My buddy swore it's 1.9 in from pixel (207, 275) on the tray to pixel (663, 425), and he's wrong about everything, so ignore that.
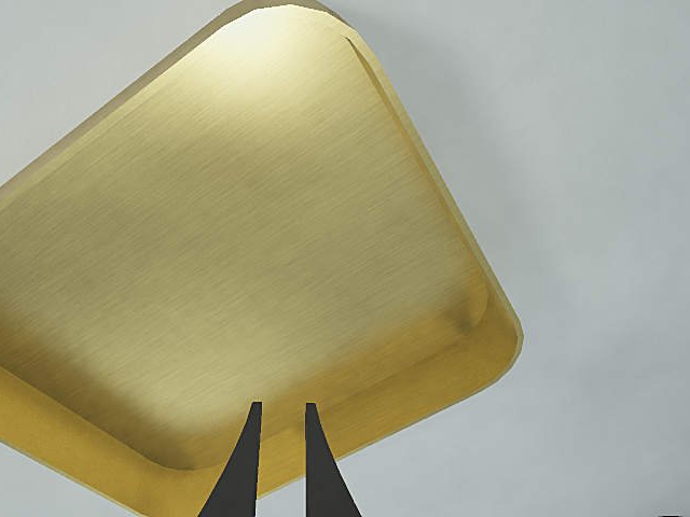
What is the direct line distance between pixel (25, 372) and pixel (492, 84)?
Approximately 7.9 in
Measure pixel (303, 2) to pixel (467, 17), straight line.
Approximately 2.1 in
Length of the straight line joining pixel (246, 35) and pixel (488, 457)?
Approximately 9.7 in
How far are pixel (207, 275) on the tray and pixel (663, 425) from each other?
Approximately 10.5 in
